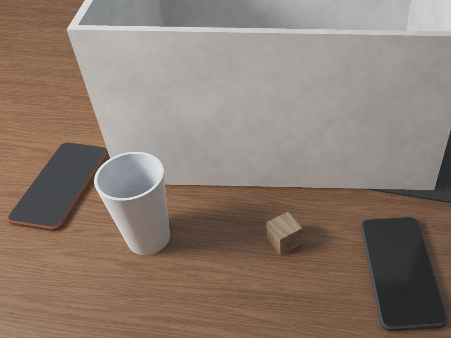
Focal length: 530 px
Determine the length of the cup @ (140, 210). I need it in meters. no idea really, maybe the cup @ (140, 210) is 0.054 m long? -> 0.115 m.
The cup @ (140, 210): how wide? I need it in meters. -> 0.063 m.
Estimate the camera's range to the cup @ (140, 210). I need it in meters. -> 0.542 m.
